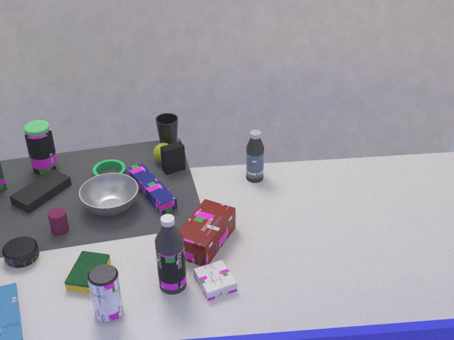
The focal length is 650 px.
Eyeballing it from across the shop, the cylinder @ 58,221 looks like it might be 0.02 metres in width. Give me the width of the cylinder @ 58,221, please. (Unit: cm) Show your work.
Depth ≈ 166.5 cm
Edges: (49, 223), (67, 219)
Apparent span = √((67 - 49)² + (223 - 219)²) = 18 px
Physical span = depth × apparent span / focal length = 166.5 × 18 / 650 = 4.6 cm
